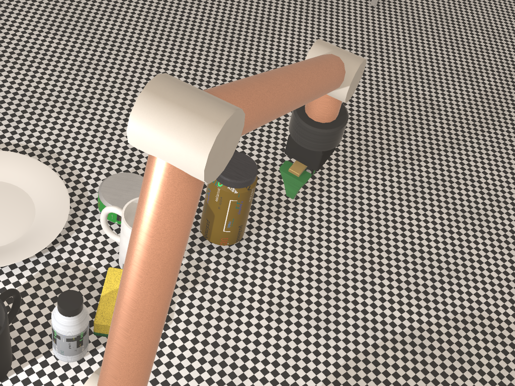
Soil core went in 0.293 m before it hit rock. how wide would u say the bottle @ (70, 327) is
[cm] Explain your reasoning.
Distance from the camera ≈ 86.7 cm
Opposite edges: (52, 326), (88, 326)
Size in pixels = 88 - 52 = 36 px
Focal length ≈ 720 px
True size = distance from the camera × size in pixels / focal length = 86.7 × 36 / 720 = 4.3 cm
